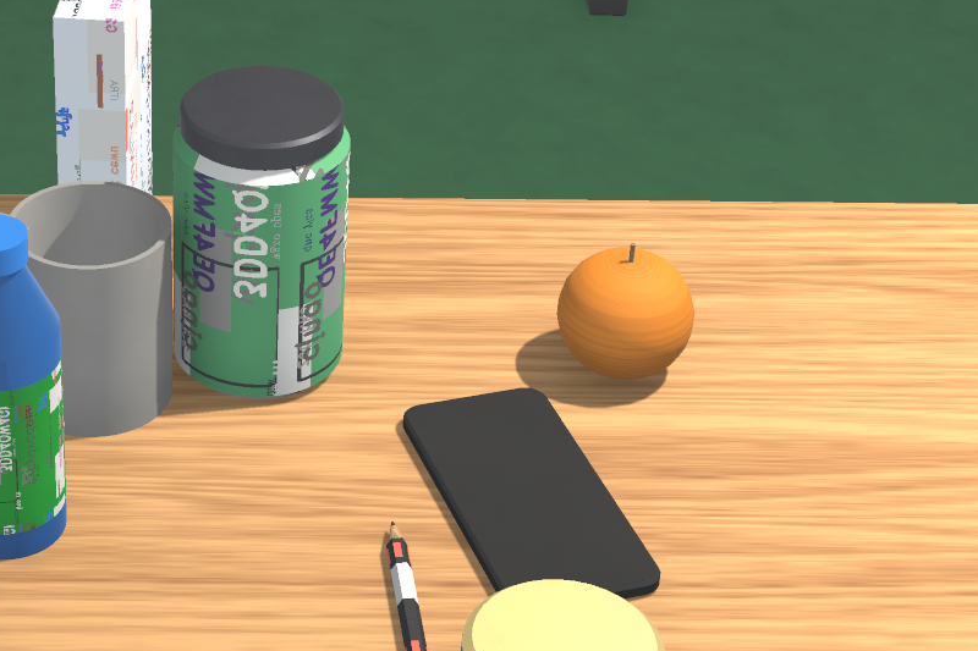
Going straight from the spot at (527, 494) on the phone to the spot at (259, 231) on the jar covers 6.9 in.
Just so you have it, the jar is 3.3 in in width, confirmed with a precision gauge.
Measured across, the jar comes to 3.3 in.
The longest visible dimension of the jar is 6.5 in.
